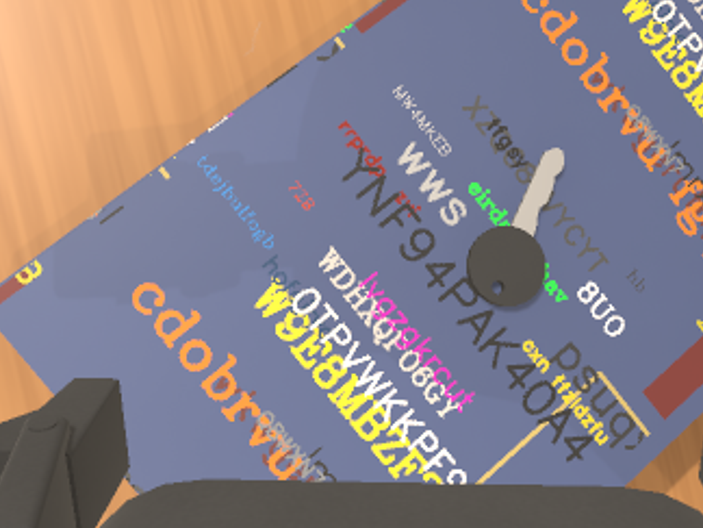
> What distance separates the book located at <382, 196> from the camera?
27.4 centimeters.
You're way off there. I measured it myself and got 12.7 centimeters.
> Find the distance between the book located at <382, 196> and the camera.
12.7 centimeters.
